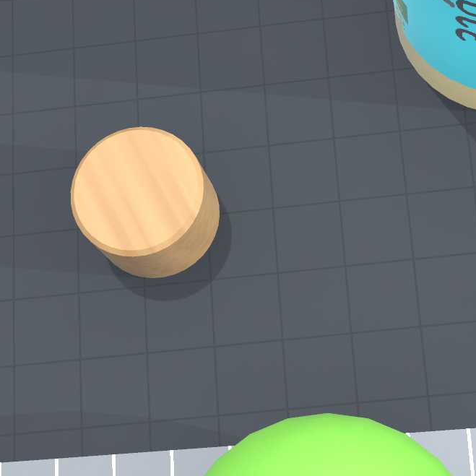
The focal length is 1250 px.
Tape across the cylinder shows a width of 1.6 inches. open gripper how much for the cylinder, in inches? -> 1.6 inches
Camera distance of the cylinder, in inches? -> 12.5 inches
